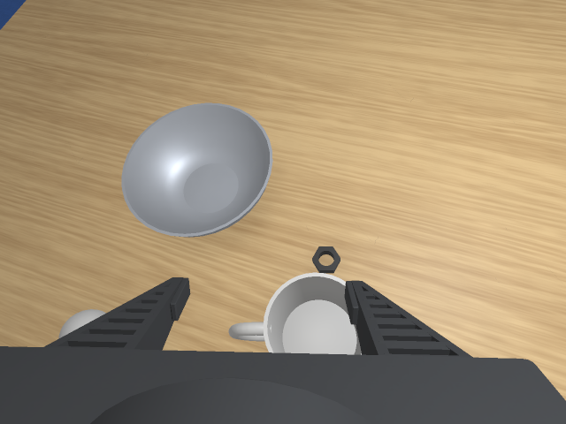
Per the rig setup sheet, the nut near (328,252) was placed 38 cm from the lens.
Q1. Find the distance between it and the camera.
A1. 38 cm.

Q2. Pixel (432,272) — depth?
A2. Around 37 cm.

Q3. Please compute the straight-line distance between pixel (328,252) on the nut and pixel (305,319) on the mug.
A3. Around 7 cm.

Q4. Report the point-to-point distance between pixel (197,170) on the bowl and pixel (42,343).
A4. Around 26 cm.

